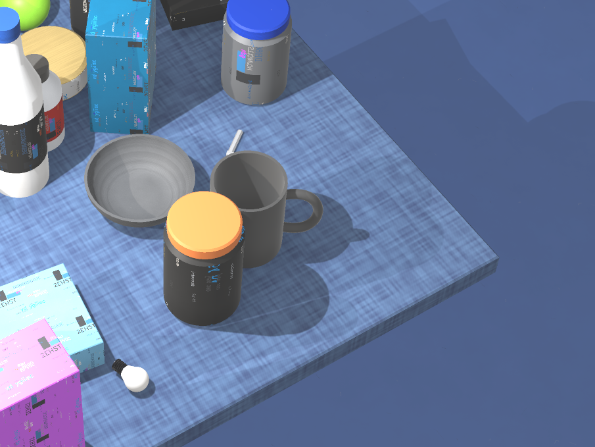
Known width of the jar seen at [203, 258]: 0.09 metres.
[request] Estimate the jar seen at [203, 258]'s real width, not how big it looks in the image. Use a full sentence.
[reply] The physical width of the jar seen at [203, 258] comes out to 0.09 metres.
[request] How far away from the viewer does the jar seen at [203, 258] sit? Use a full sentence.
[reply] The camera is separated from the jar seen at [203, 258] by 1.85 metres.
